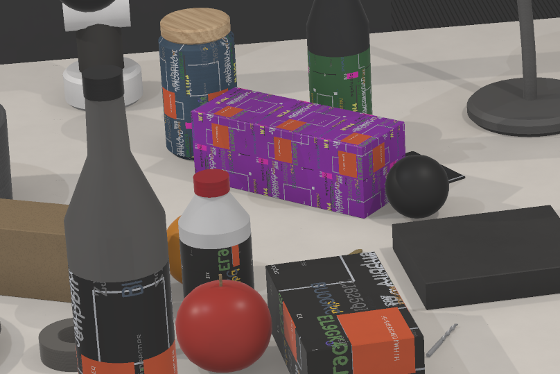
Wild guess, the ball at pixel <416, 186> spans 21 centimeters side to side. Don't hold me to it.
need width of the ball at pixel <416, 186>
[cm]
6 centimeters.
